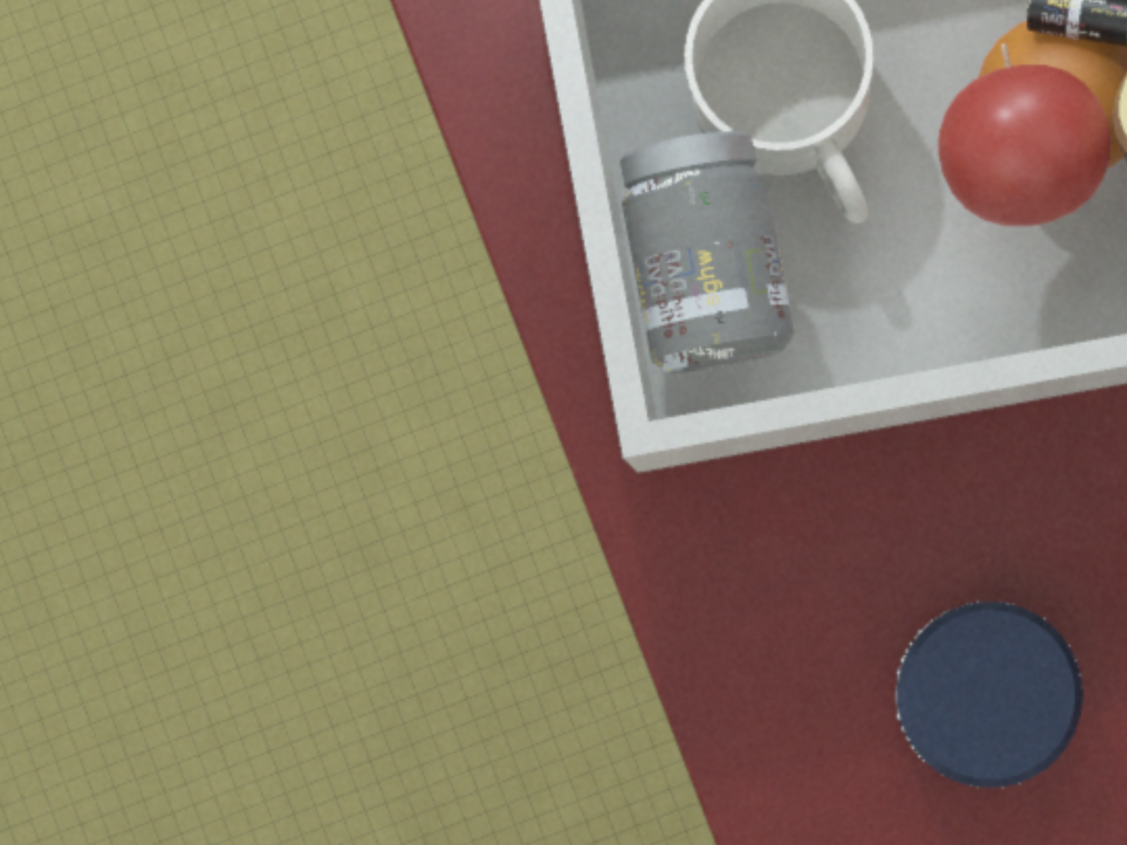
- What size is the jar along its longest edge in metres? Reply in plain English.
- Around 0.1 meters, longest side.
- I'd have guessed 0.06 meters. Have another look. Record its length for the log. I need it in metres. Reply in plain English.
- I make the jar about 0.1 meters.
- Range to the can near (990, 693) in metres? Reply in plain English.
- 1.6 meters, roughly.
